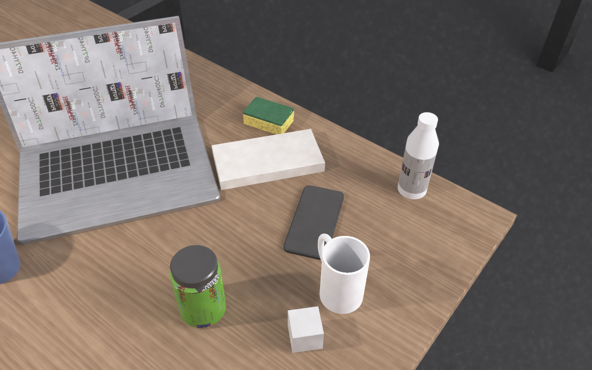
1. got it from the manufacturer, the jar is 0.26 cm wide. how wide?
Roughly 6.5 cm. The 0.26 cm figure must have the wrong number or unit.
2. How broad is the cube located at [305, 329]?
4.6 cm
